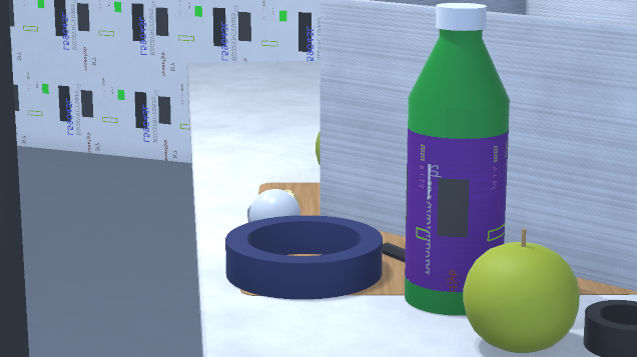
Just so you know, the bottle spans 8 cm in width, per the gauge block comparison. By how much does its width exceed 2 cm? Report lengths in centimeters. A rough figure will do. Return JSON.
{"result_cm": 6}
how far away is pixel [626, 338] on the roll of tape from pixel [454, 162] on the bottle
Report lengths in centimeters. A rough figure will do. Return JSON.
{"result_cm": 19}
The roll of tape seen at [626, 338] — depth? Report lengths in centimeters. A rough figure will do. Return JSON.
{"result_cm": 87}
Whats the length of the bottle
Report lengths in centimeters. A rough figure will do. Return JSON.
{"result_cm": 25}
